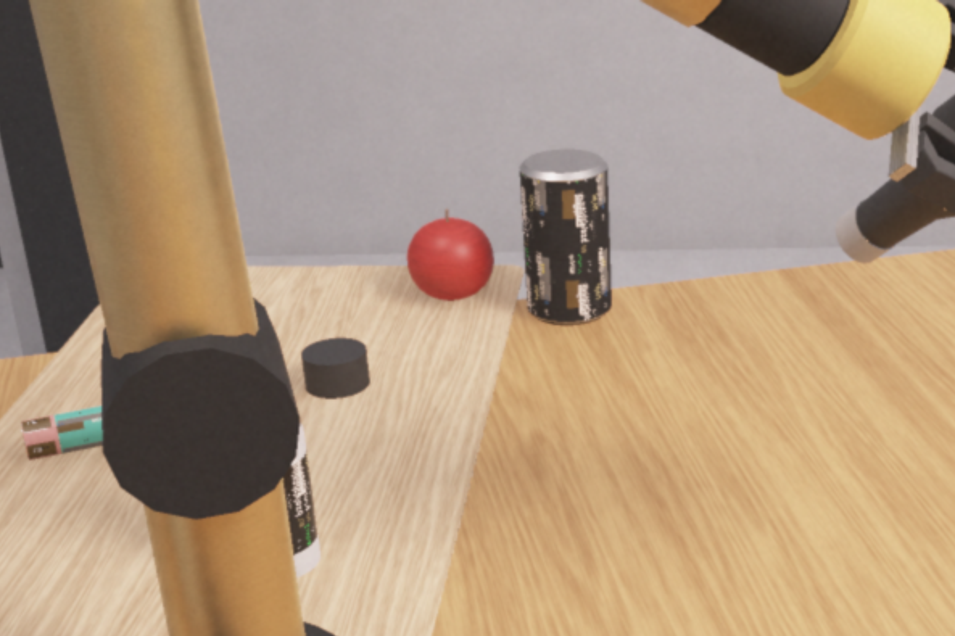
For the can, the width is 64 mm.
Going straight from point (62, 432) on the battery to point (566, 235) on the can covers 376 mm.
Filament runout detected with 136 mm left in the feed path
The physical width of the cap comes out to 44 mm.
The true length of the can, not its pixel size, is 131 mm.
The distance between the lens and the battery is 977 mm.
